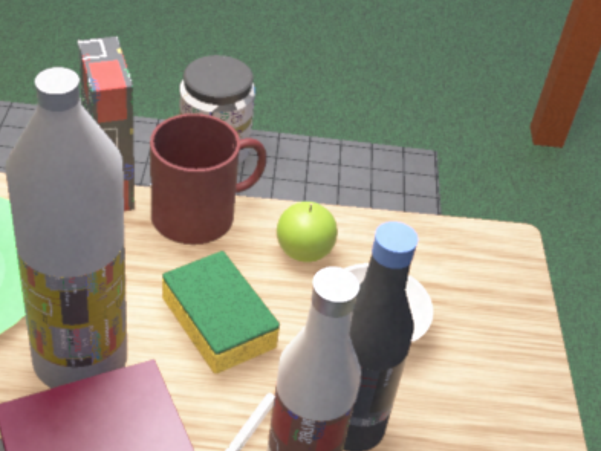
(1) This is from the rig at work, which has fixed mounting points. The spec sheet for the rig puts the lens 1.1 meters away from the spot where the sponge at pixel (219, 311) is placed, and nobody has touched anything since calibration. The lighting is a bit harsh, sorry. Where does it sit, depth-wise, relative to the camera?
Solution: 1.1 meters
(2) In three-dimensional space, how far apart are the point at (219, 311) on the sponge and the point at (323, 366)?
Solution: roughly 0.269 meters
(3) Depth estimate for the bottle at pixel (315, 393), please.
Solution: roughly 0.869 meters
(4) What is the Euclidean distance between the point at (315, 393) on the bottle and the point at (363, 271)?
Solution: roughly 0.339 meters
